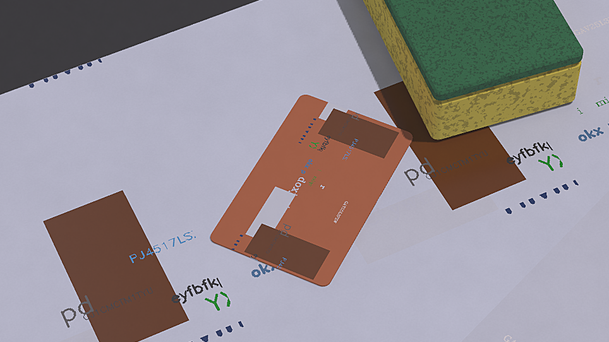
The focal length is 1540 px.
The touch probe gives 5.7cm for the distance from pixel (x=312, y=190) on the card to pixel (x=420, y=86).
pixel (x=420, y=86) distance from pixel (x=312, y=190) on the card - 5.7cm
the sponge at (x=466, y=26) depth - 58.2cm
